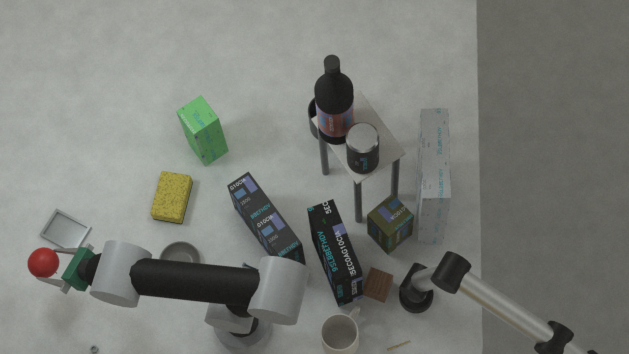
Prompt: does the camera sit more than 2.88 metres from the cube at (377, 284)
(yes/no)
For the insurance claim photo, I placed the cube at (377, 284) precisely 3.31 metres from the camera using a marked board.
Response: yes

